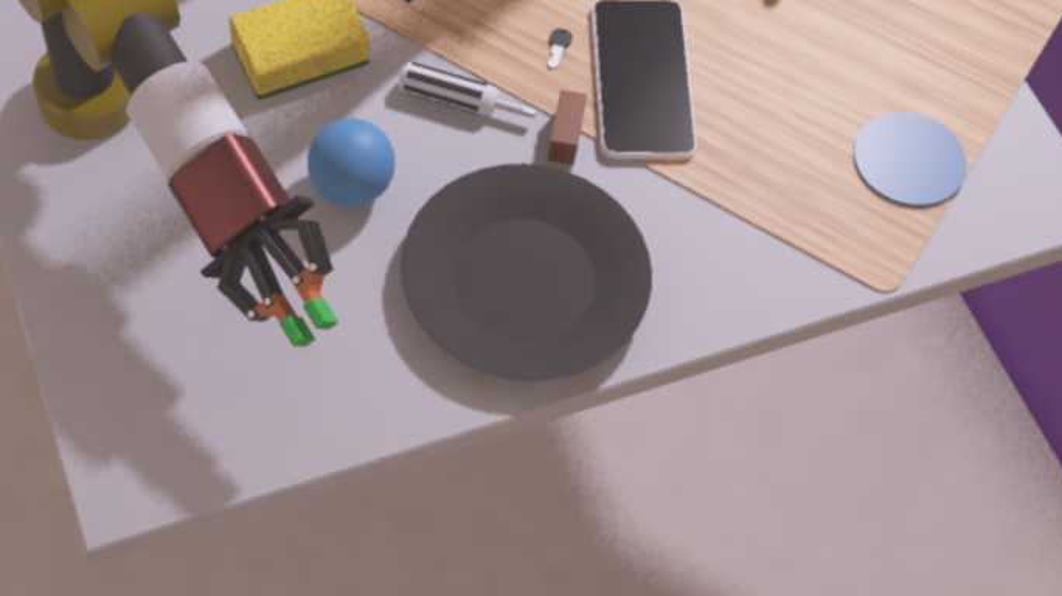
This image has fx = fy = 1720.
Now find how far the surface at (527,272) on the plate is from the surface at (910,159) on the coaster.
Around 1 ft
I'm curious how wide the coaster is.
Around 0.3 ft
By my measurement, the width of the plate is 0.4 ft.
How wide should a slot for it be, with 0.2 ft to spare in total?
0.6 ft
